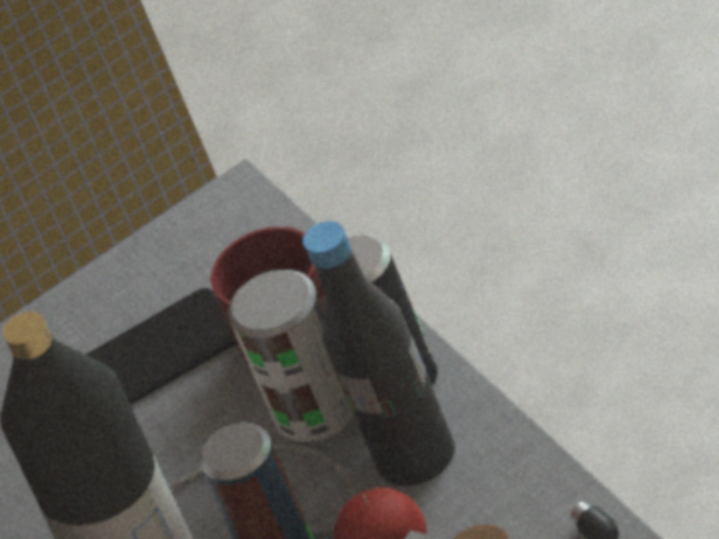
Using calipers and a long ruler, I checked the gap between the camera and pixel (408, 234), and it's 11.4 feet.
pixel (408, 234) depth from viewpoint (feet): 11.4
